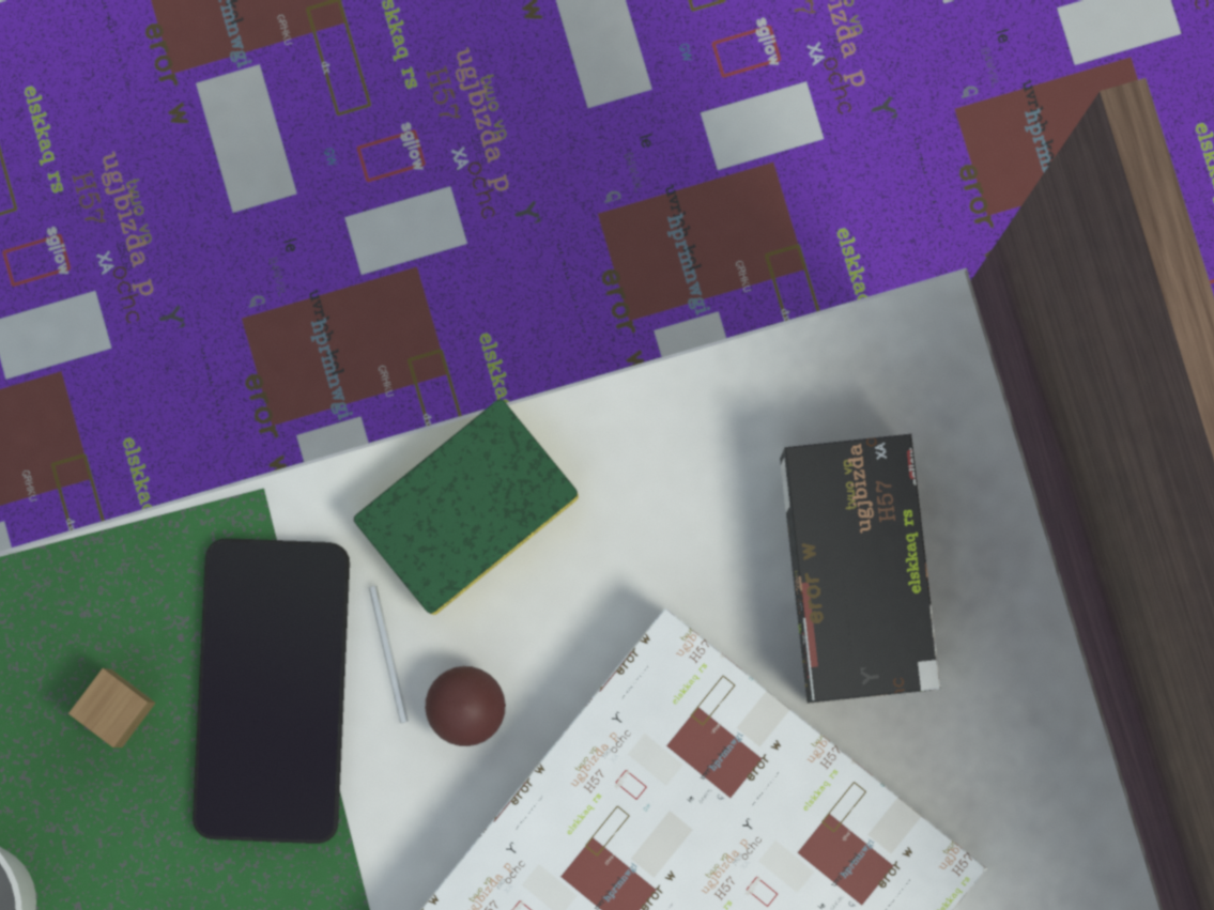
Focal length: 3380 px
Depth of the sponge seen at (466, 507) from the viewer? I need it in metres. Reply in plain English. It's about 1.79 m away.
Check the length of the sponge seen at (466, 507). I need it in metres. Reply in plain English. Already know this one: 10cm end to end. It's 0.1 m long.
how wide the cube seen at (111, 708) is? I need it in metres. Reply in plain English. 0.03 m
